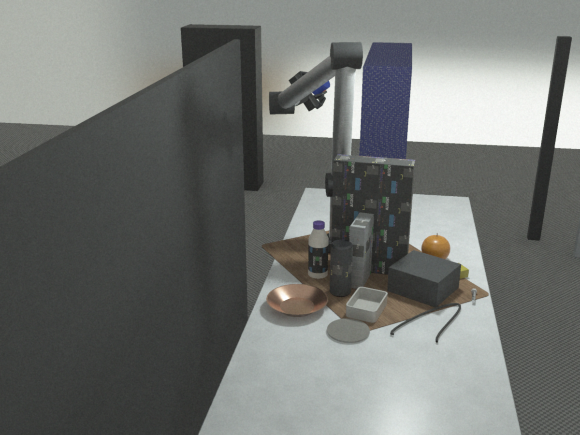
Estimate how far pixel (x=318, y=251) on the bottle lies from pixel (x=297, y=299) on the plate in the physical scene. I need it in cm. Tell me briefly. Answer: Roughly 15cm in a straight line.
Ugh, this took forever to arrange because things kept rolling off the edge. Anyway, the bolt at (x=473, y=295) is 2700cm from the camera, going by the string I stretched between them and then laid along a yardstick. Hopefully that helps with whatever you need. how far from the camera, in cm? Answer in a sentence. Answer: I think there's been a mix-up: it looks like 161cm, not 2700cm.
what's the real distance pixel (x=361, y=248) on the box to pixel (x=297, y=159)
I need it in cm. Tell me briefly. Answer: Close to 401cm.
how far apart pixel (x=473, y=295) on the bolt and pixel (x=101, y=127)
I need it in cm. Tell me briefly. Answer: approx 95cm
